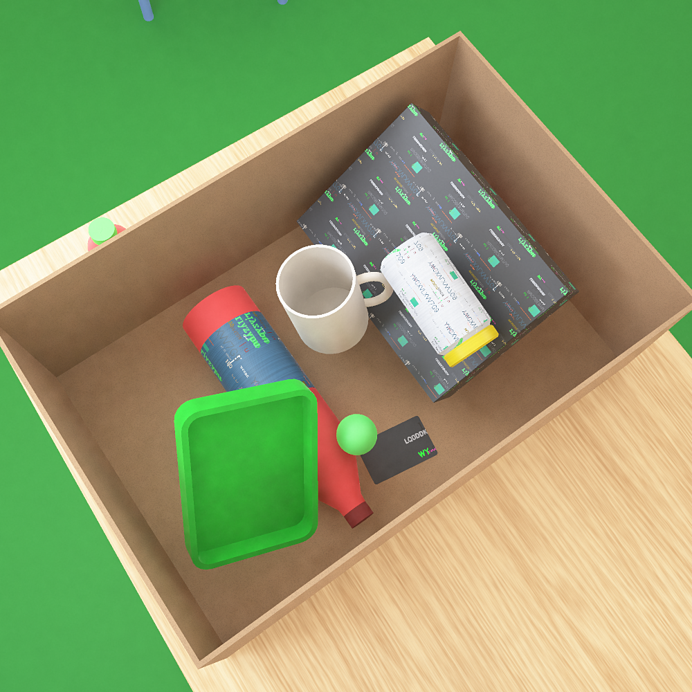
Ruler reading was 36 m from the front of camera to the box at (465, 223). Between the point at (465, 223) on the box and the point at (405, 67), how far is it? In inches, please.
7.3 inches

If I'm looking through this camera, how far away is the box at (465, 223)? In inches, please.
Roughly 36.2 inches. The 36 m figure must have the wrong number or unit.

